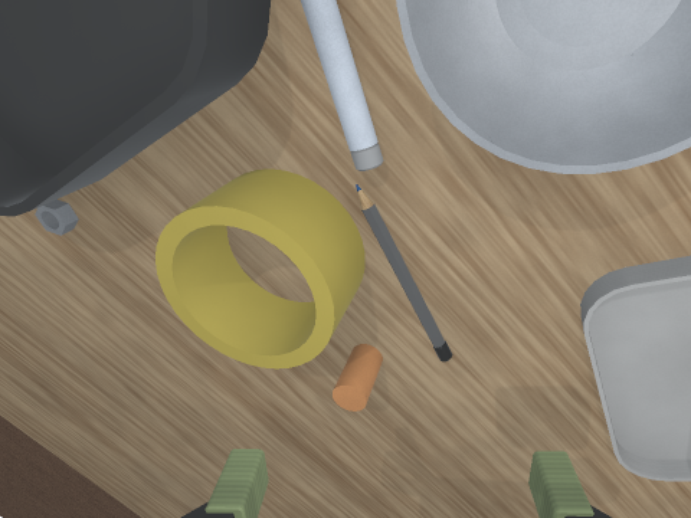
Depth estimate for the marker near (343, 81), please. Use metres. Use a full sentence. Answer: Along the camera's viewing axis, the marker near (343, 81) is 0.183 meters out.
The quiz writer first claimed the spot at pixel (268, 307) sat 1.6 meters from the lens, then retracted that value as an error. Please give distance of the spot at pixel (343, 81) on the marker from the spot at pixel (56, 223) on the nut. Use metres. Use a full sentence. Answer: Measured in 3D, the distance from the spot at pixel (343, 81) on the marker to the spot at pixel (56, 223) on the nut is 0.226 meters.
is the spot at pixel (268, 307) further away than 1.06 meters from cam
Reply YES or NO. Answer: NO
